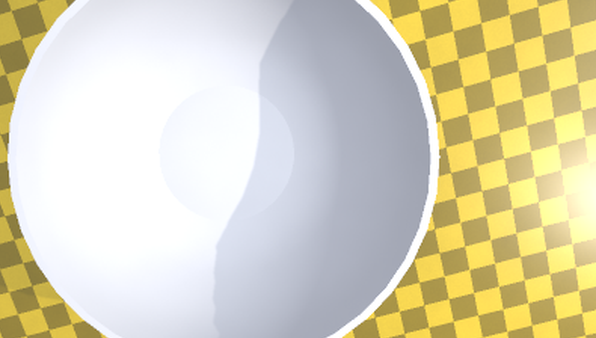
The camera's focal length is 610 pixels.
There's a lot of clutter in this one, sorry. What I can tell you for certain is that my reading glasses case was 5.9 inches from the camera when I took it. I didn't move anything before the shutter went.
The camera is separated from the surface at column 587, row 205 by 11.8 inches.
